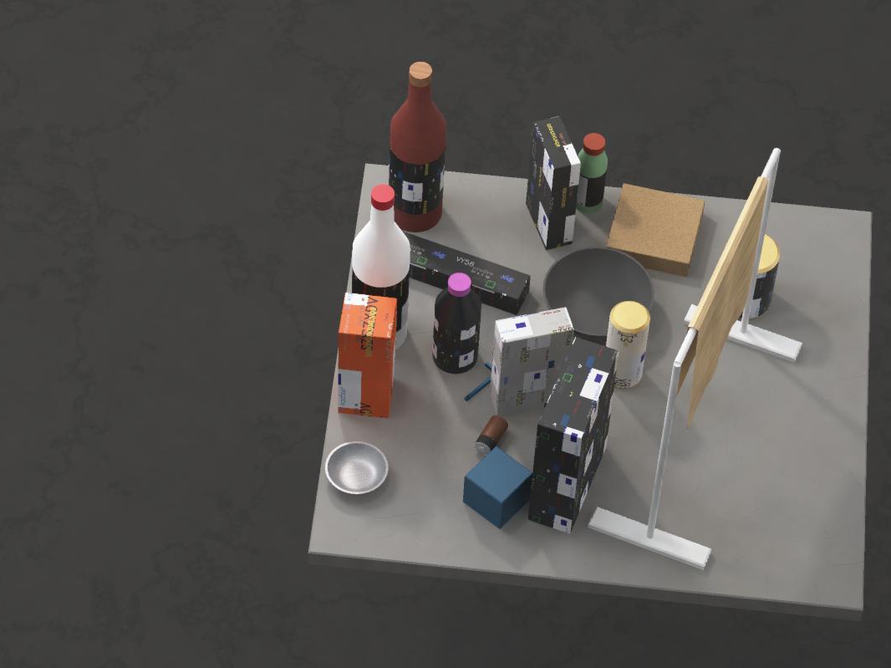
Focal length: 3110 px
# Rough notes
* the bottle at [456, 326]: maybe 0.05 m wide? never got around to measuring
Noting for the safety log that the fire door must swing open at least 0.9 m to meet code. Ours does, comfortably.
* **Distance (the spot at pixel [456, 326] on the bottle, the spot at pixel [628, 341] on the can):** 0.23 m
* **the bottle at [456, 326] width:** 0.06 m
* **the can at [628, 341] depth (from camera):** 4.09 m
